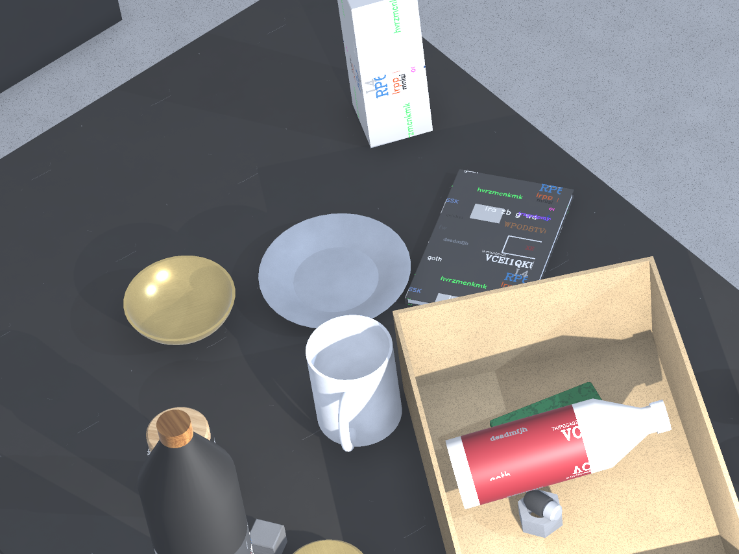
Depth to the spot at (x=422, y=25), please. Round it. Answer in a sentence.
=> The depth is 4.6 m.
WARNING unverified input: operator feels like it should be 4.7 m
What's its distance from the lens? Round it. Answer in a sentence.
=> It's 4.6 m away.
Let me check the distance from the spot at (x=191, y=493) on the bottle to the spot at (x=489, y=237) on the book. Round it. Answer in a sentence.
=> The distance is about 0.6 m.
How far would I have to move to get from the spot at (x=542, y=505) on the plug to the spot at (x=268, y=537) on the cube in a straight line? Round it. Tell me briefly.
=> About 0.3 m apart.
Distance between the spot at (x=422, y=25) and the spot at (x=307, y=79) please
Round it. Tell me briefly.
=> Roughly 1.4 m in a straight line.
